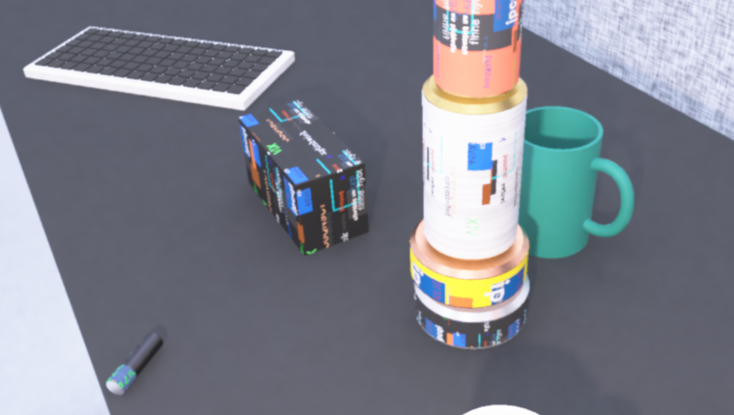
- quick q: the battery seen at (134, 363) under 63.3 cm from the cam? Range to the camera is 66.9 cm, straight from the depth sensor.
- No.
